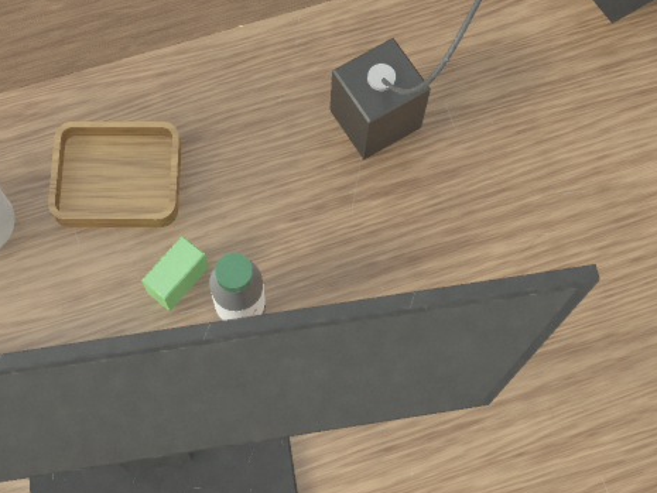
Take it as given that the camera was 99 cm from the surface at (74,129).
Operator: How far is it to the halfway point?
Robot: 49.5 cm
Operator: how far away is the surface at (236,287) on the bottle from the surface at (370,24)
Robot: 34.5 cm
